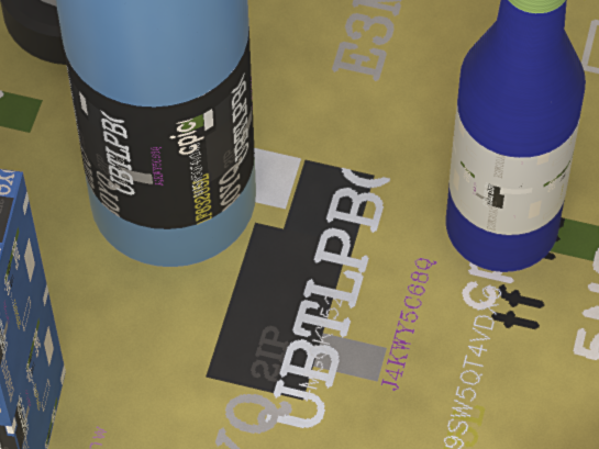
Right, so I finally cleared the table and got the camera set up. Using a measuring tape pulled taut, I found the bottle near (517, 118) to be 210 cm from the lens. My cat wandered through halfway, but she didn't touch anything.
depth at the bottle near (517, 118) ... 210 cm
